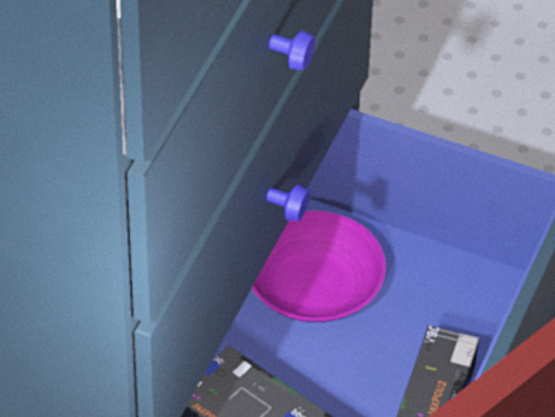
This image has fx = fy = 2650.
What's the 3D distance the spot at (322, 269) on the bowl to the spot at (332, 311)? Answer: 0.05 meters
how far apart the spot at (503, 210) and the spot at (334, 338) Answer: 0.18 meters
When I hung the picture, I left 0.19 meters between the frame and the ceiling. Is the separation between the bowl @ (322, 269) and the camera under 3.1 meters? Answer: Yes
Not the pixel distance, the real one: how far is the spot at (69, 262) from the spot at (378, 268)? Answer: 0.52 meters
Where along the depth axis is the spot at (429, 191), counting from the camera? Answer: 2.23 meters
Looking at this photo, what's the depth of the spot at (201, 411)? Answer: 2.07 meters
